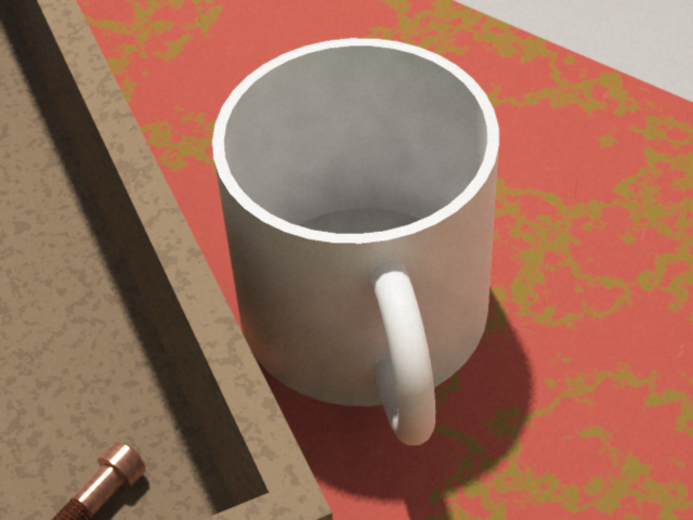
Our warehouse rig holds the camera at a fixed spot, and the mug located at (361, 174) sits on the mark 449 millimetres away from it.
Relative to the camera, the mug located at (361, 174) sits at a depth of 449 millimetres.
